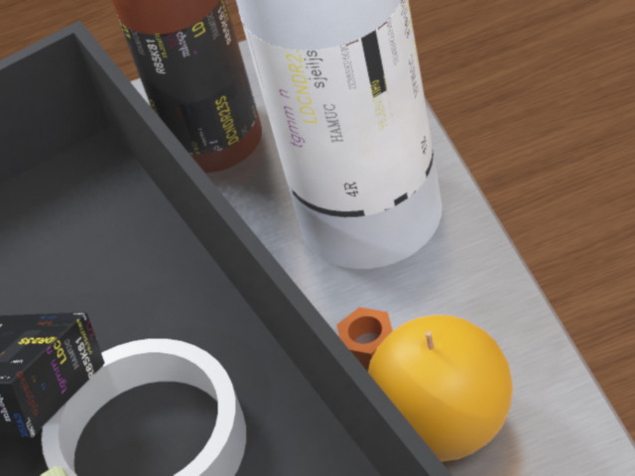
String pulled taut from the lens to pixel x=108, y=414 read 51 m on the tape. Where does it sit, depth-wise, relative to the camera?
Roughly 0.706 m. The 51 m figure must have the wrong number or unit.
